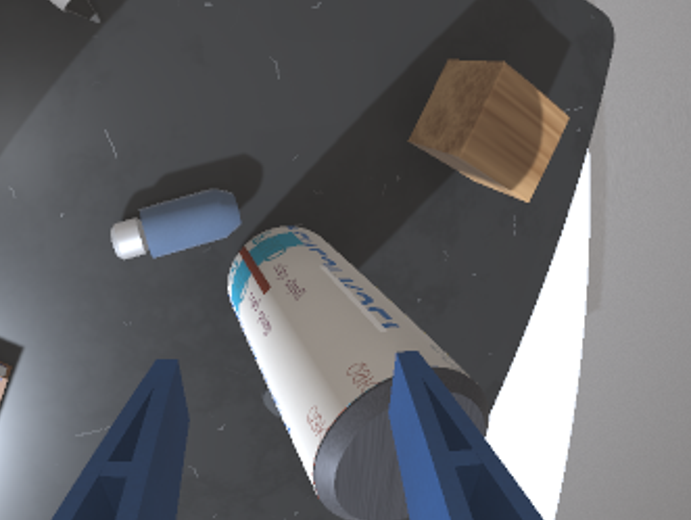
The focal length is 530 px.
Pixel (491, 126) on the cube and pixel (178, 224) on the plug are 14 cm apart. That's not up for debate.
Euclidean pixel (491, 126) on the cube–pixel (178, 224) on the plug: 14 cm
